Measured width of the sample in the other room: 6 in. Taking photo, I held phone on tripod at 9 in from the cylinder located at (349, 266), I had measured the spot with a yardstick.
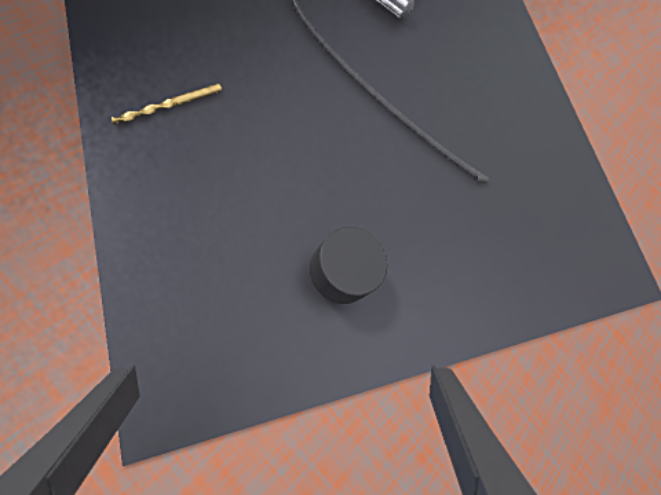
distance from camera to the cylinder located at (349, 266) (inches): 9
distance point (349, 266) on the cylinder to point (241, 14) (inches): 8
